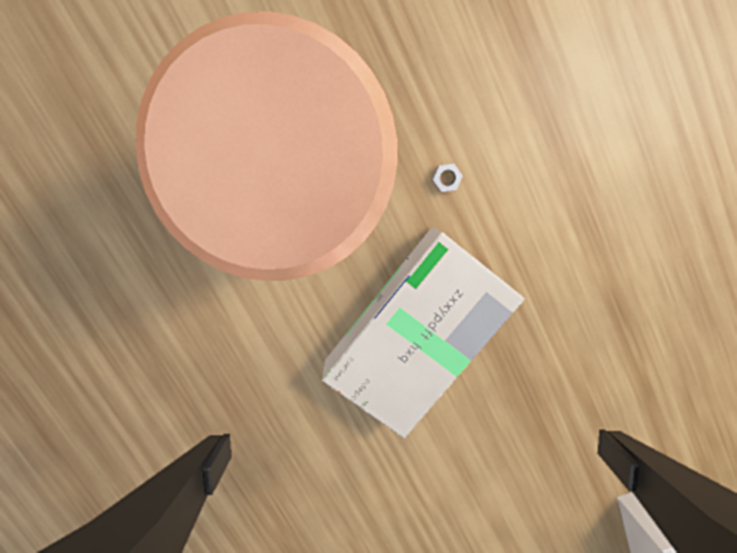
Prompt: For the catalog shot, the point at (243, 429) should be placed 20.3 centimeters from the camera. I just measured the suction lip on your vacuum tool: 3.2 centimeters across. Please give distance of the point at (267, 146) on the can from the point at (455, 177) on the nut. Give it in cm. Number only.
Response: 13.7

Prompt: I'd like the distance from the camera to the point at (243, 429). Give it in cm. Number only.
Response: 25.9

